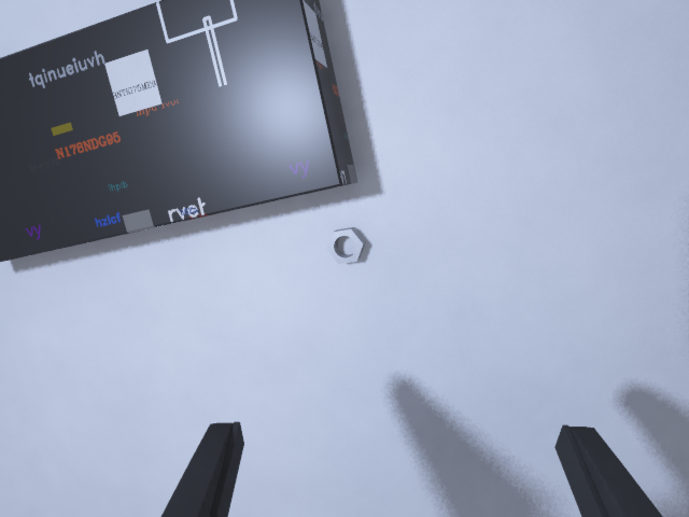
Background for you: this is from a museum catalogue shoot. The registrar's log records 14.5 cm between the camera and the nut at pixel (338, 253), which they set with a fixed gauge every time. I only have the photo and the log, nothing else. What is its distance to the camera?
14.5 cm
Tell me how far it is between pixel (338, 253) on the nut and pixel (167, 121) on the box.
6 cm
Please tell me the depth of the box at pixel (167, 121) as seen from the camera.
13 cm
